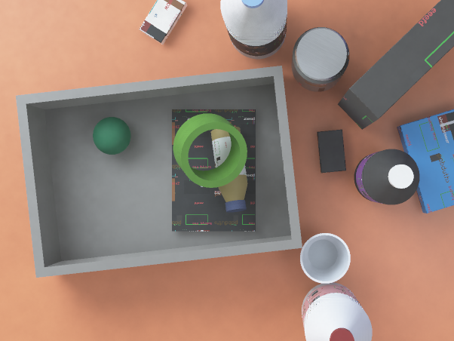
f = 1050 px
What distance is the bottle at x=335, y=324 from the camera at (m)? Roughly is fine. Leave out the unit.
1.3

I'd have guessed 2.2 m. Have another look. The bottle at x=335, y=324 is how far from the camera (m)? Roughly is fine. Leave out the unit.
1.3

